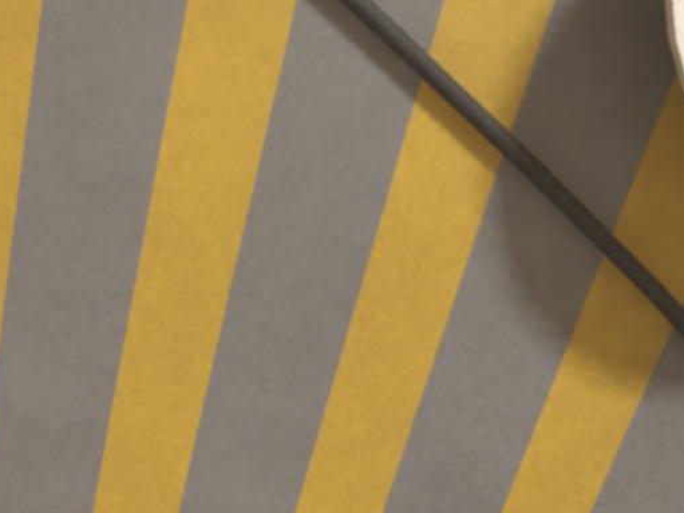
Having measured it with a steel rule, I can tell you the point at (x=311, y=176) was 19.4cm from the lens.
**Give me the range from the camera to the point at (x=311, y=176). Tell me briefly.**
That's 19.4cm.

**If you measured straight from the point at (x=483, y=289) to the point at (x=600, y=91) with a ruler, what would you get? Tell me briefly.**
It comes to 6.5cm.

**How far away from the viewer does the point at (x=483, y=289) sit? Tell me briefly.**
The camera is 20.1cm from the point at (x=483, y=289).

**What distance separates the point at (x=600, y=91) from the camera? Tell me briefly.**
That's 18.5cm.

